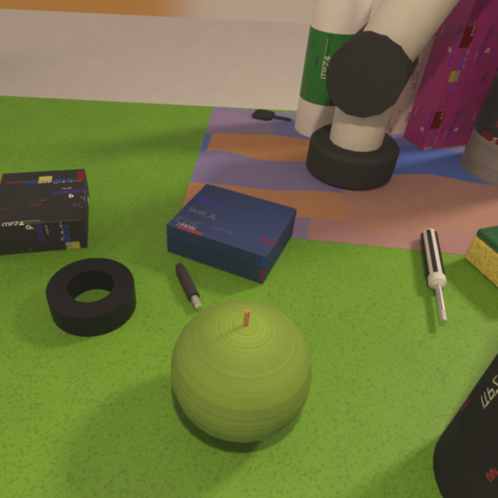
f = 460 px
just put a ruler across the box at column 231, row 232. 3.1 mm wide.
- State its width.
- 3.1 mm can't be right. It looks like about 89 mm.
